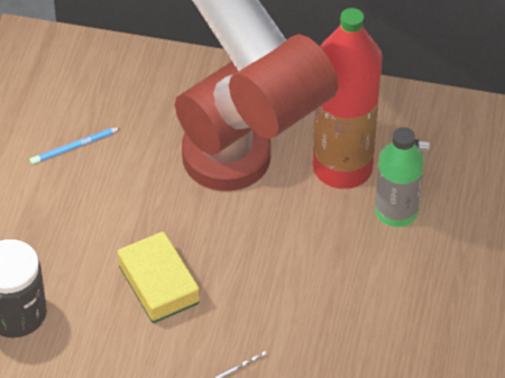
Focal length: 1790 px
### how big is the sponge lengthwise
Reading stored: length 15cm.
15cm end to end.

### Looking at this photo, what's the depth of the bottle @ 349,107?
Depth: 319cm.

